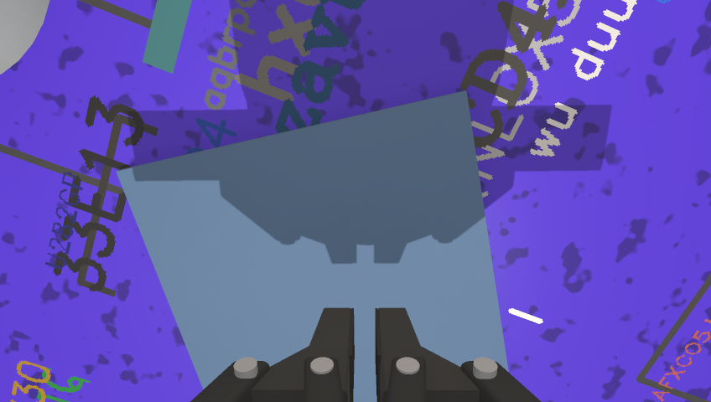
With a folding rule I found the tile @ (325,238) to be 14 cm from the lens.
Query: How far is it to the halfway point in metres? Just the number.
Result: 0.07
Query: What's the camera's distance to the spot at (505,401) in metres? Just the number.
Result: 0.08
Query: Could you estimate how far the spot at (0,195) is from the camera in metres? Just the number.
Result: 0.139
